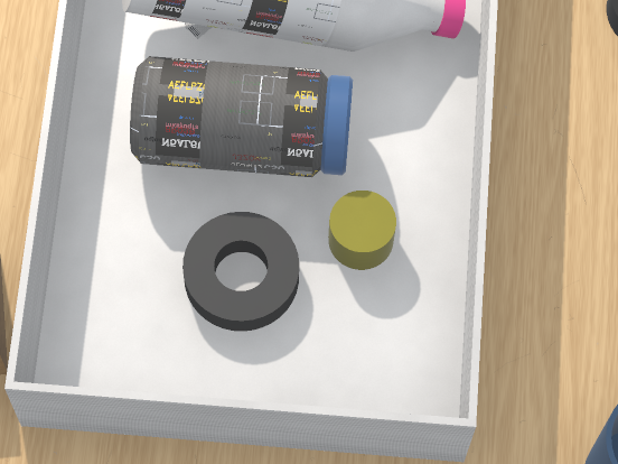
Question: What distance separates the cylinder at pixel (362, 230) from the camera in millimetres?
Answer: 1164

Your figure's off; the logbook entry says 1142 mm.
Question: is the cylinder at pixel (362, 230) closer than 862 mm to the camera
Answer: Nope

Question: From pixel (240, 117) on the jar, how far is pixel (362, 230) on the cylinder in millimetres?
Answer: 96

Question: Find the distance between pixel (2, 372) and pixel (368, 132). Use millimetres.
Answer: 263

